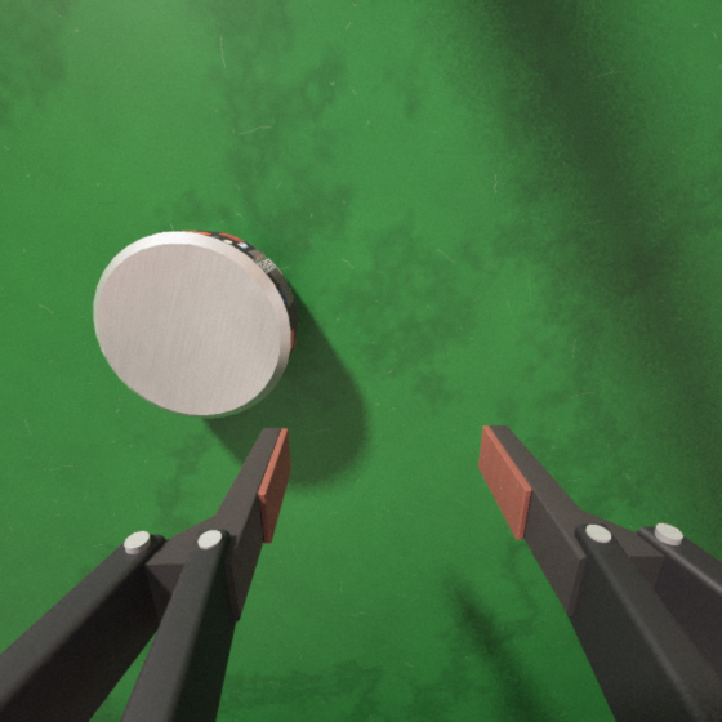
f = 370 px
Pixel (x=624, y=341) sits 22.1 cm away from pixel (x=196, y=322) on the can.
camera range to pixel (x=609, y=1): 15.4 cm.
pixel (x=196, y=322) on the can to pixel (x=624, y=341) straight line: 22.1 cm.
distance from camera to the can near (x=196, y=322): 16 cm.
